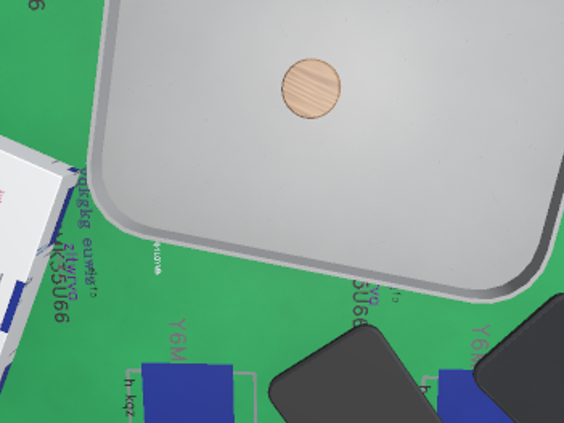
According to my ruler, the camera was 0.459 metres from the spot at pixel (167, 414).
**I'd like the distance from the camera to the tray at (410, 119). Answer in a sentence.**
Measured from the camera, the tray at (410, 119) is 0.414 metres away.

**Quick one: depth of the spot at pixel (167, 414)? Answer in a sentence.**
The range from the camera to the spot at pixel (167, 414) is 0.459 metres.

